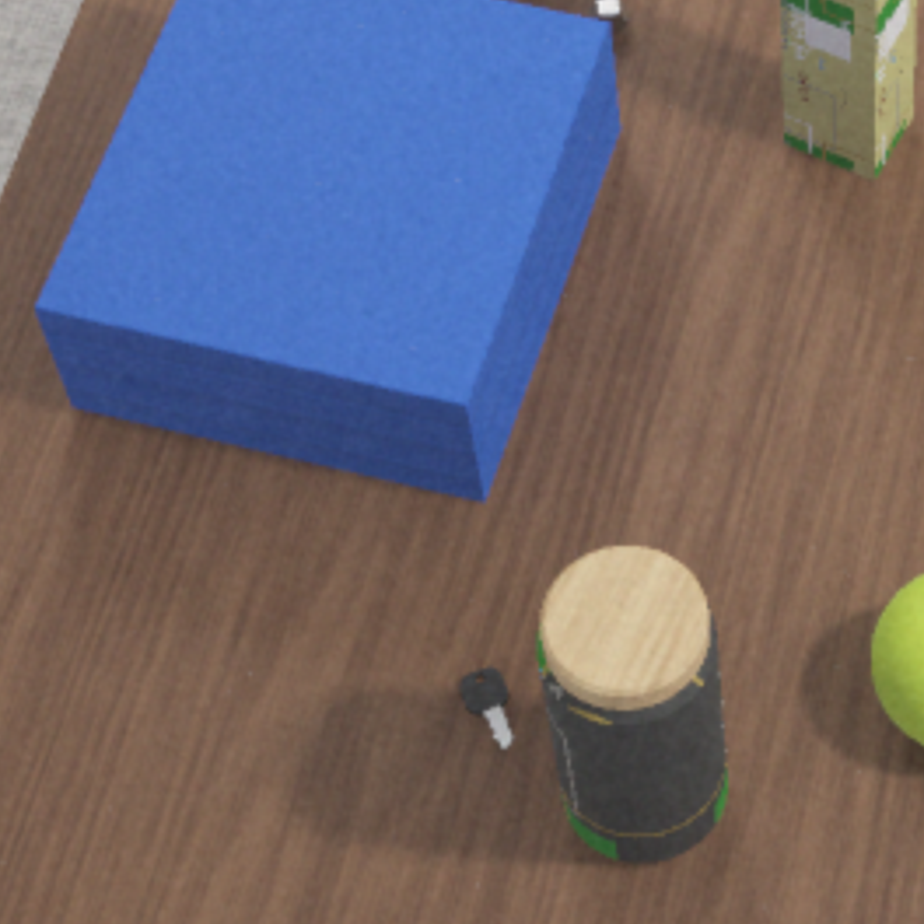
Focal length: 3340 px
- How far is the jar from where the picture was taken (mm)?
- ~1197 millimetres
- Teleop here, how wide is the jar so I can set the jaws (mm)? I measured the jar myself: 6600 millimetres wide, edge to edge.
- It looks closer to 64 millimetres, so I'd double-check that 6600 millimetres.
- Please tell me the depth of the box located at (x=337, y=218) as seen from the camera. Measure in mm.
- ~1383 millimetres
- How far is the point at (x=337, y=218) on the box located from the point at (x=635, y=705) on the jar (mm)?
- ~292 millimetres
